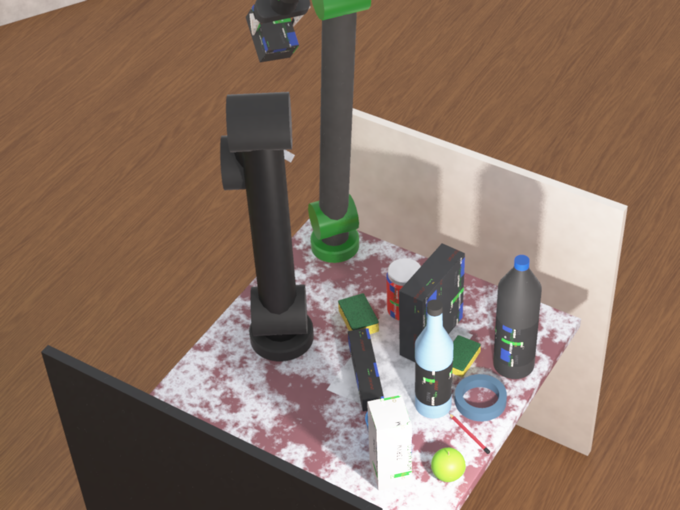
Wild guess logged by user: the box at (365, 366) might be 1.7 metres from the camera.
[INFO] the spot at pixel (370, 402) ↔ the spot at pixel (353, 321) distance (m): 0.4
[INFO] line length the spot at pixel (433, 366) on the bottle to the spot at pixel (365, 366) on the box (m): 0.2
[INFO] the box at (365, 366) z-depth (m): 2.9
